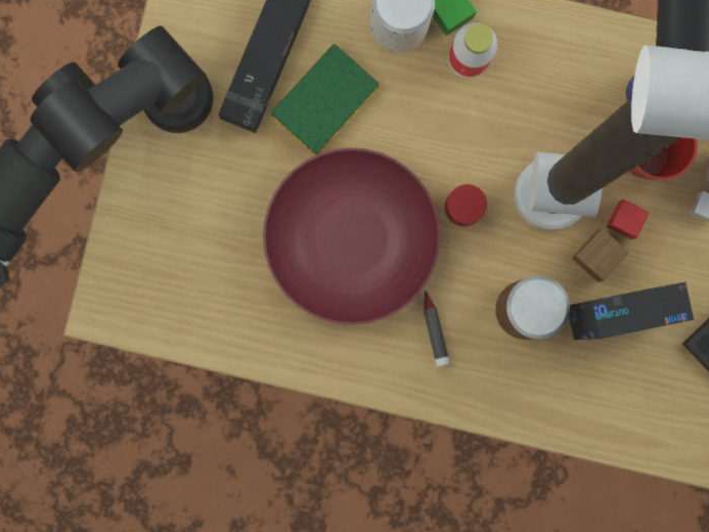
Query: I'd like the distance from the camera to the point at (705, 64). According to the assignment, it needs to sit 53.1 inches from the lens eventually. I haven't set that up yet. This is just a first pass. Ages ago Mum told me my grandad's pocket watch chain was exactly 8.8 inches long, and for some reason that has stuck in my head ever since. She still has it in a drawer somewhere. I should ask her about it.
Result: 44.7 inches
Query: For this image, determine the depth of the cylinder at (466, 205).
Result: 71.7 inches
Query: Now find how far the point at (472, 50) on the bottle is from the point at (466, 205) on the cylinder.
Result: 6.9 inches
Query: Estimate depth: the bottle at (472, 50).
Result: 68.8 inches
